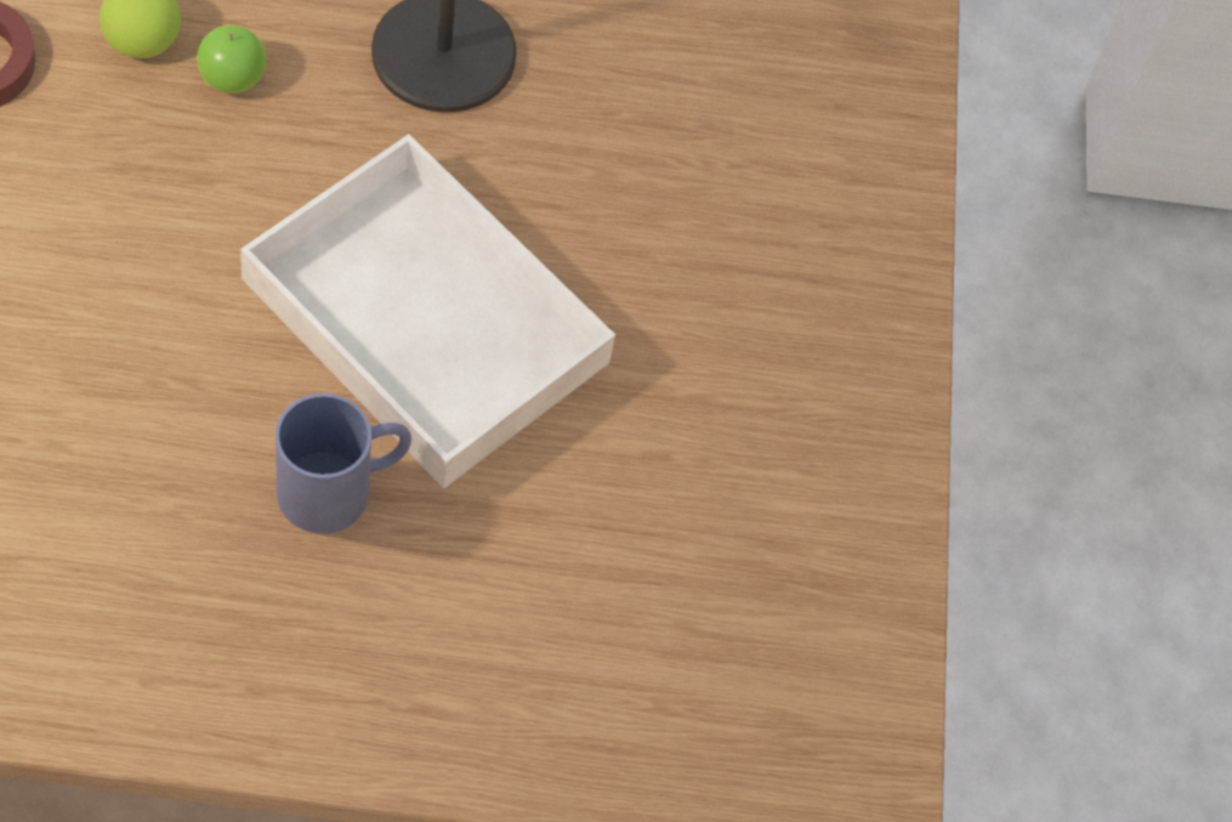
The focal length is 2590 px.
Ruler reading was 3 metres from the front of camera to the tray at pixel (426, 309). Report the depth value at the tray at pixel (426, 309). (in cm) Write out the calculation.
Distance ≈ 300.0 cm (given)
So the depth is 300.0 cm.
